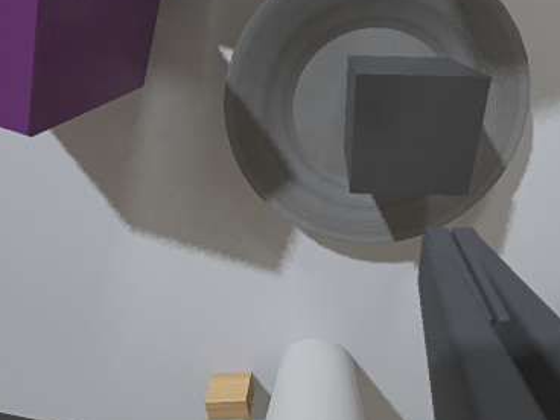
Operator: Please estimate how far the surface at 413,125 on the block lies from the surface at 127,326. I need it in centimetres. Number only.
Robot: 28.9
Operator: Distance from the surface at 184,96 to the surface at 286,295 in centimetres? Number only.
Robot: 17
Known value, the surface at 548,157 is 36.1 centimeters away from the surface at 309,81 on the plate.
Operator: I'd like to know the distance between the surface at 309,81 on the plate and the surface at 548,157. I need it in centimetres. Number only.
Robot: 36.1
